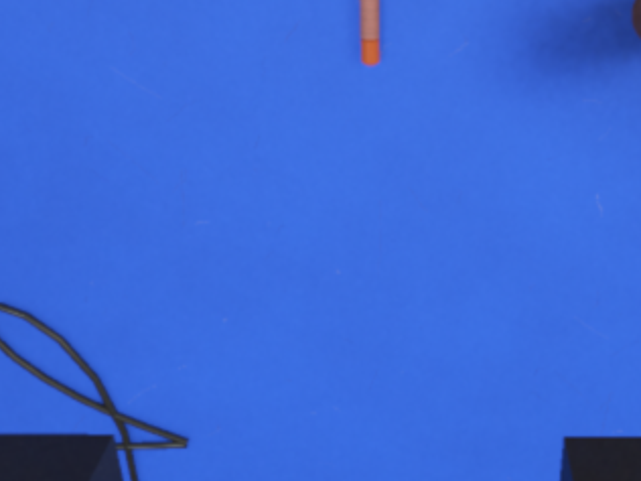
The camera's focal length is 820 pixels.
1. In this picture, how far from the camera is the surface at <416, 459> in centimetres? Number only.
39.4
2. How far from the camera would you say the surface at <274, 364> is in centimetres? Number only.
37.5
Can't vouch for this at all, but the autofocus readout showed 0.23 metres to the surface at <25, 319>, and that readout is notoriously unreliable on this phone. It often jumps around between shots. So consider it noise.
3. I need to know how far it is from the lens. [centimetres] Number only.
37.2
